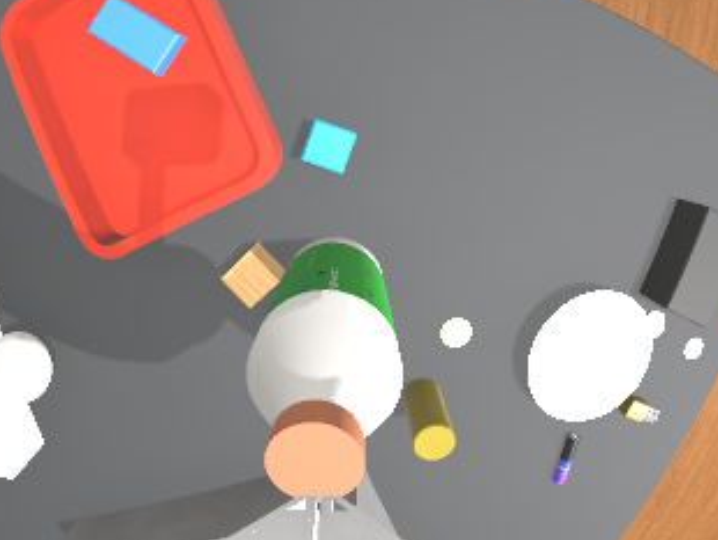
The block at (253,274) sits 0.284 m from the camera.
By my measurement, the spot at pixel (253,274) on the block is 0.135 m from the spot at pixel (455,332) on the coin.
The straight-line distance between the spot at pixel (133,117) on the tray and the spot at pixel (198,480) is 0.273 m.
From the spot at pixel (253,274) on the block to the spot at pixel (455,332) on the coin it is 0.135 m.
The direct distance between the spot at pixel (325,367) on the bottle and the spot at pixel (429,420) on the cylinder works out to 0.14 m.
